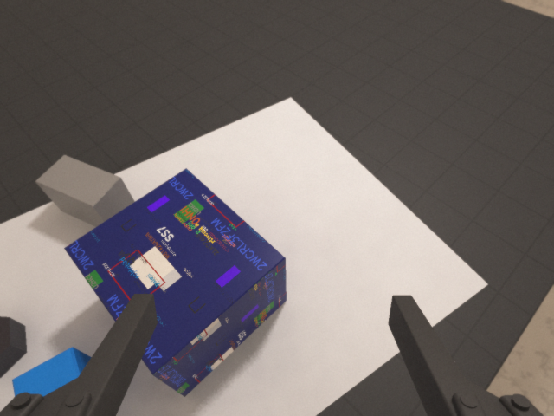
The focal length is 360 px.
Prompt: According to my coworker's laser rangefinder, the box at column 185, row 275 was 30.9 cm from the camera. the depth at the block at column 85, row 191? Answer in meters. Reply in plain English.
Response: The camera is 0.416 m from the block at column 85, row 191.

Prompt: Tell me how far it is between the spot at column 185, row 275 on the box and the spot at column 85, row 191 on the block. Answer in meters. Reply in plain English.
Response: I get 0.194 m.

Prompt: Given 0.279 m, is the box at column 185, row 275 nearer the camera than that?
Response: no

